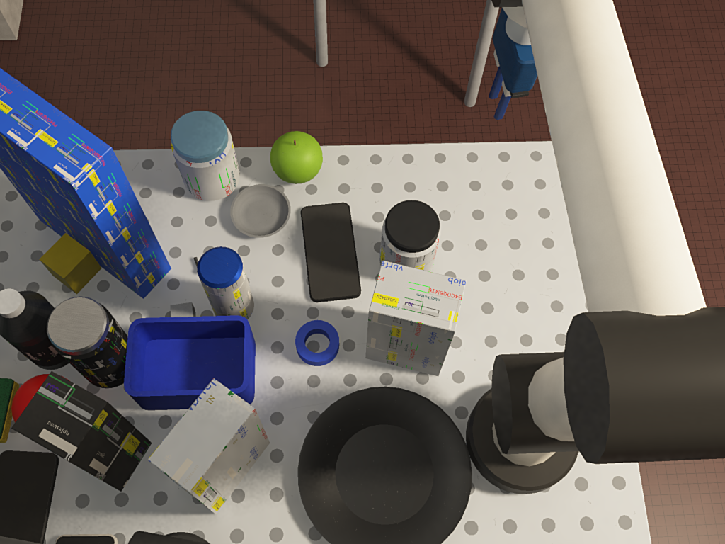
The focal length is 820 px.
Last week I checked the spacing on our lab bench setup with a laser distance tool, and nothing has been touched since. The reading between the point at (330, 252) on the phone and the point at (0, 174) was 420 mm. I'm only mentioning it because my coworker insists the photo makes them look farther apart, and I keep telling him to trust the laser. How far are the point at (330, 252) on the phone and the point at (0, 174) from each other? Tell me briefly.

420 mm, as you mentioned.

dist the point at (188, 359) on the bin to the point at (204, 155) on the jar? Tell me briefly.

I get 227 mm.

